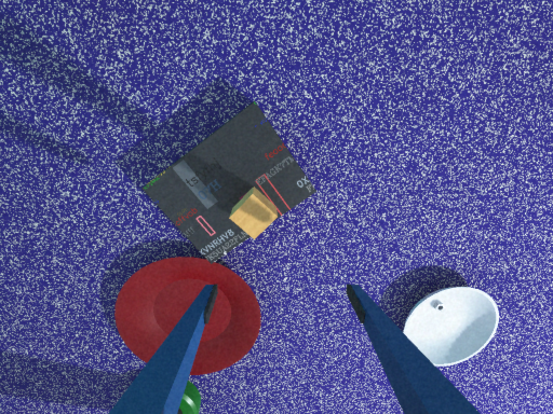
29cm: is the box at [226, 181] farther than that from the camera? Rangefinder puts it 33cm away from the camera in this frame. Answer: Yes
